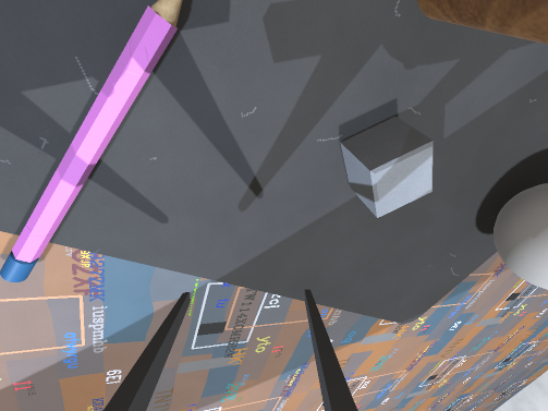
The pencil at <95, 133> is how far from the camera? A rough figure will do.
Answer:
It's roughly 10 centimeters from the lens.
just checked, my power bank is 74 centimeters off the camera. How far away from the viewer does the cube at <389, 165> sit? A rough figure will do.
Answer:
Approximately 12 centimeters.
